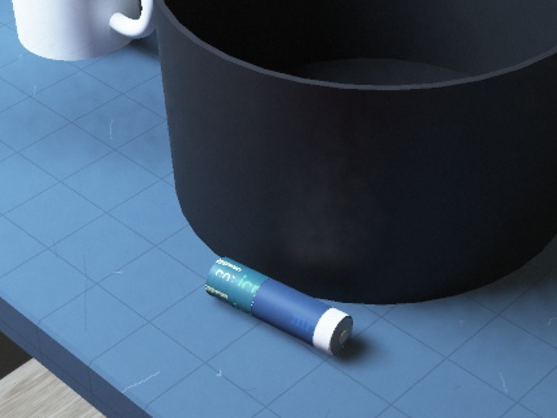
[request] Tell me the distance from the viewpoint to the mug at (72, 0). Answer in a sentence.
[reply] The range from the camera to the mug at (72, 0) is 70 cm.
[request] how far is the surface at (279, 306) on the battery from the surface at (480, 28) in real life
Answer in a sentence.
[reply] A string stretched from the surface at (279, 306) on the battery to the surface at (480, 28) would measure 21.5 cm.
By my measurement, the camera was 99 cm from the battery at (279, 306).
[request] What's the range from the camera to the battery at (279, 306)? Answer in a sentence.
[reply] The battery at (279, 306) sits 99 cm from the camera.
